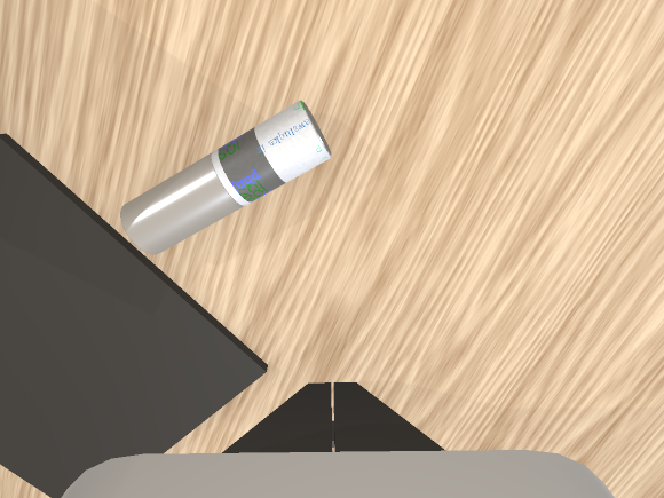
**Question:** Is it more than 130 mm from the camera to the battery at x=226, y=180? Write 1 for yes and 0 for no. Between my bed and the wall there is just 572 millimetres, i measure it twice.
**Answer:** 0

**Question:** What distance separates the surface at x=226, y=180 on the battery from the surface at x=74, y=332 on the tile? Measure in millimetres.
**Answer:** 68 mm

